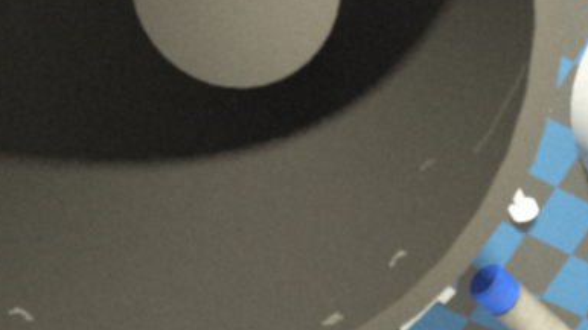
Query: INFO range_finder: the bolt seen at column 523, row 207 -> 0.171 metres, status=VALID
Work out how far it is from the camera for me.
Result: 0.171 metres.
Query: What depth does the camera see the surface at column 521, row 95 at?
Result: 0.061 metres.
